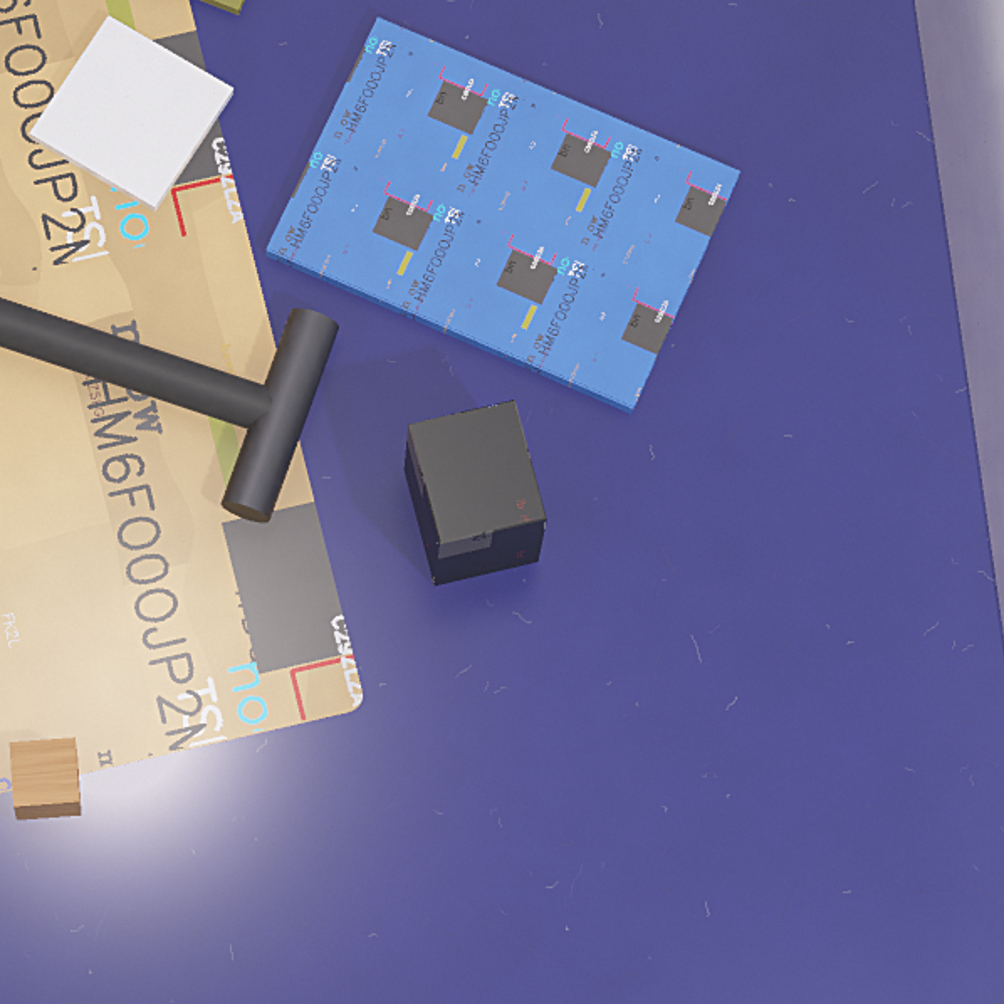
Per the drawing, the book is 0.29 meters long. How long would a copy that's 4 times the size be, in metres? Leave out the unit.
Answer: 1.16
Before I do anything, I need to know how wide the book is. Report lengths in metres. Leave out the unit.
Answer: 0.2
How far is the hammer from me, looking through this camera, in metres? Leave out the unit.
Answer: 3.57
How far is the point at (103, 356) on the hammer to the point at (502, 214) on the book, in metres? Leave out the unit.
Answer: 0.31
